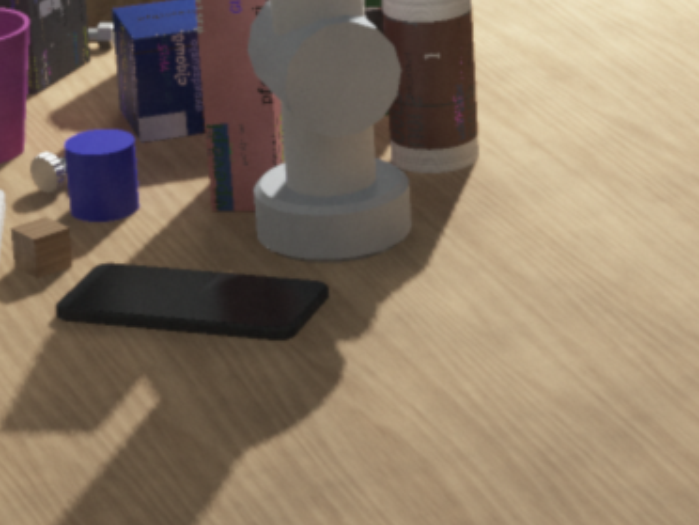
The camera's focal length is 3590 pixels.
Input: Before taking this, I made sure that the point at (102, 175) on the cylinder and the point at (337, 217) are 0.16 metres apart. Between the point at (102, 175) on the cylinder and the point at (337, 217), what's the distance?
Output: 0.16 metres
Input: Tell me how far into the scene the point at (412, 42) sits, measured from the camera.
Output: About 2.1 metres
